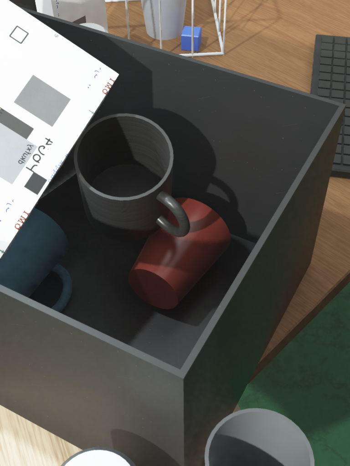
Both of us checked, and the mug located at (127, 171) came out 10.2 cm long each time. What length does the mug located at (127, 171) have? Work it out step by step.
Real span = 10.2 cm (your figure)
So the length is 10.2 cm.
